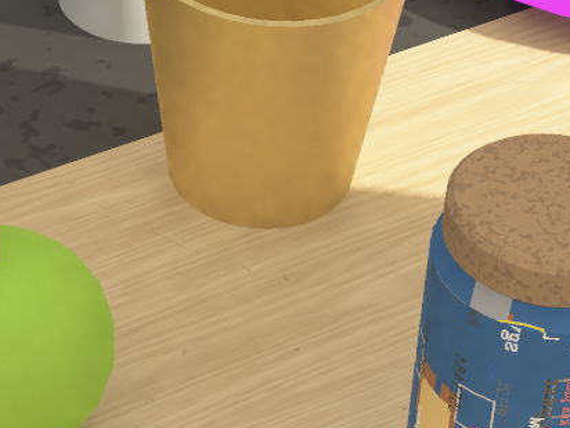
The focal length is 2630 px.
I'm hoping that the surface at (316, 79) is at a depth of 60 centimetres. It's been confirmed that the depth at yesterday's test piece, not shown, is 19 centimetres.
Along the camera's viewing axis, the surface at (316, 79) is 83.5 centimetres out.
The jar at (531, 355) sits 69.5 centimetres from the camera.
